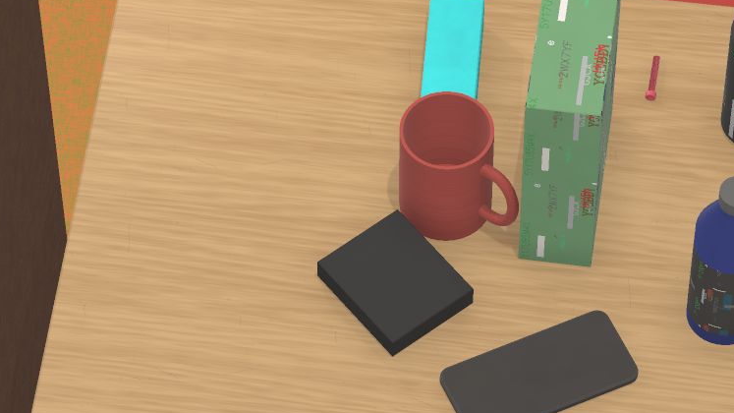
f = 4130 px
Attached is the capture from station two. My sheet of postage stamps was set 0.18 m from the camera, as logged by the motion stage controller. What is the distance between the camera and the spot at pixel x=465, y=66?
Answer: 3.52 m
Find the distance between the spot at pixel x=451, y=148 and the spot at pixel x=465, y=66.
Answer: 0.08 m
